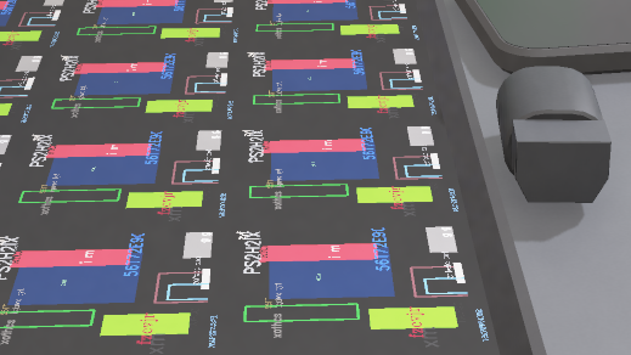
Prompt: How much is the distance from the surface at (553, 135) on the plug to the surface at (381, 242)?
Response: ~179 centimeters

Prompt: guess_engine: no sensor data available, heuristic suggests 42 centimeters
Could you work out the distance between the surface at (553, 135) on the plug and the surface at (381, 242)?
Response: The distance is about 179 centimeters.

